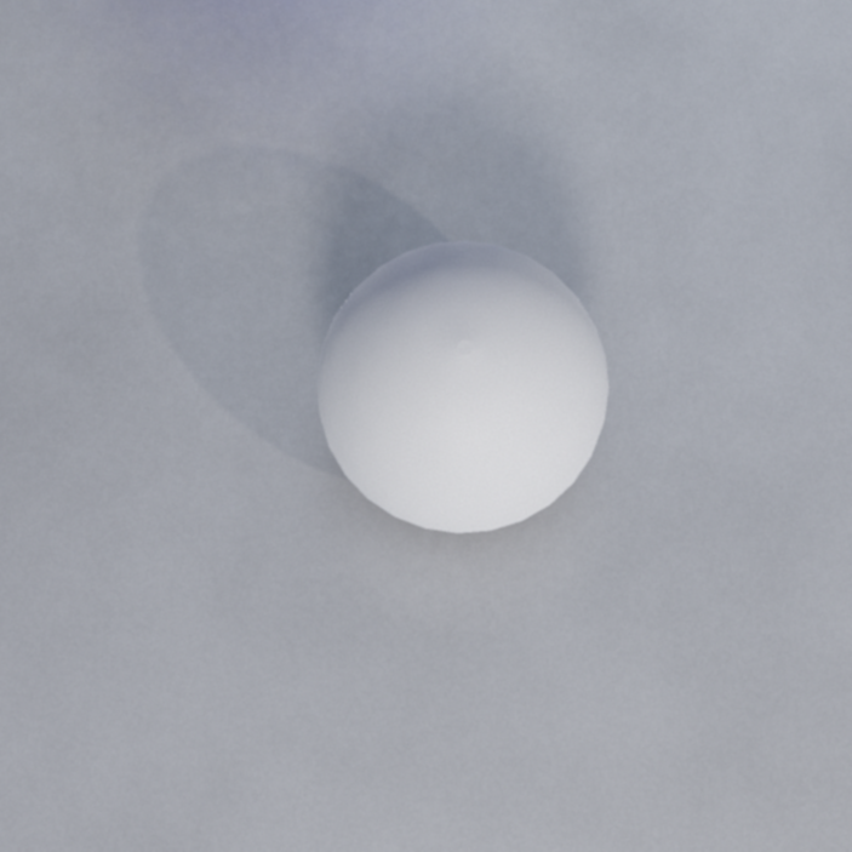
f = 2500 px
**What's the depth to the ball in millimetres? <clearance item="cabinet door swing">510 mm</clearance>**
Around 346 mm.

